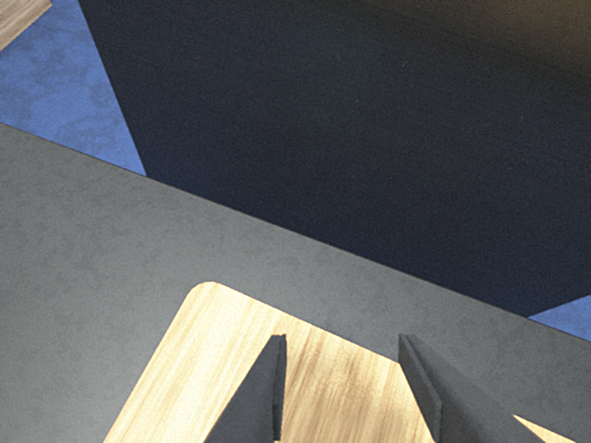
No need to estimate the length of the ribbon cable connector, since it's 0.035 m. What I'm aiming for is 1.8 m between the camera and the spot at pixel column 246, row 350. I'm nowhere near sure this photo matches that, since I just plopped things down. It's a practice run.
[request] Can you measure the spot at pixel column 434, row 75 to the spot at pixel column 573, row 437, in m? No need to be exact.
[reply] 0.26 m
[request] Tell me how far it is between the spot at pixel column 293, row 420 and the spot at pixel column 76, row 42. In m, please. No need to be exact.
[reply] 1.45 m
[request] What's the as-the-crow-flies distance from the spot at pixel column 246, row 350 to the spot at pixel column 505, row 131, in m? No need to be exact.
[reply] 0.26 m
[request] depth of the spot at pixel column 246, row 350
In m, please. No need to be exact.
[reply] 0.23 m
